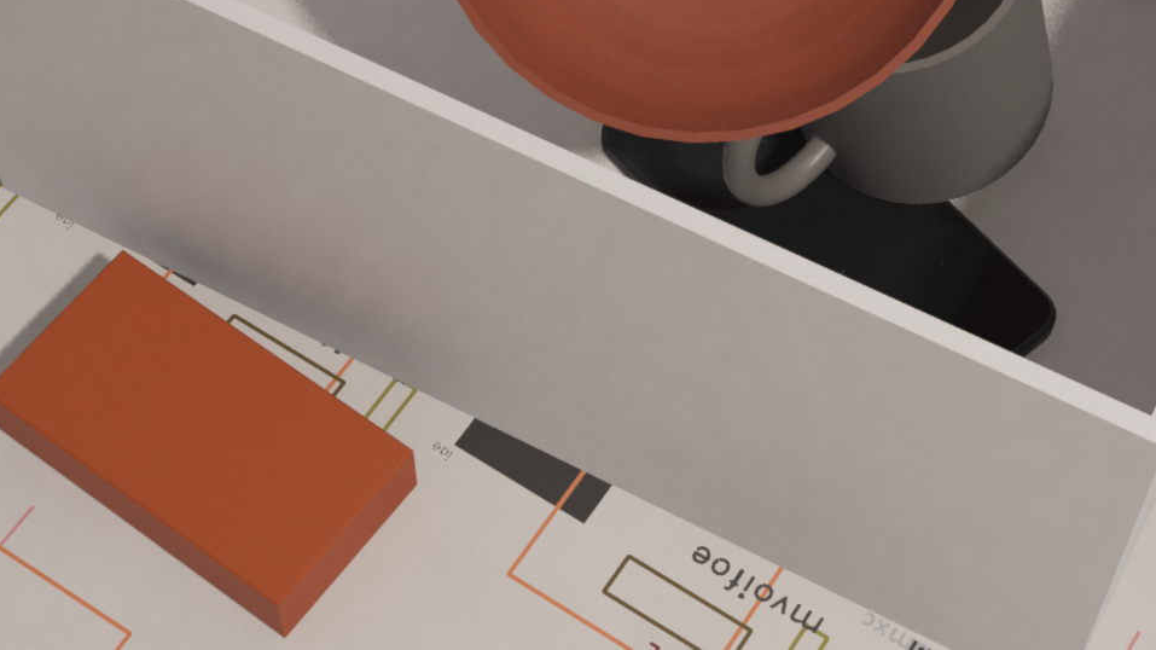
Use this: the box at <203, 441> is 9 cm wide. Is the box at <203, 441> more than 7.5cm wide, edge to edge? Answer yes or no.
Yes
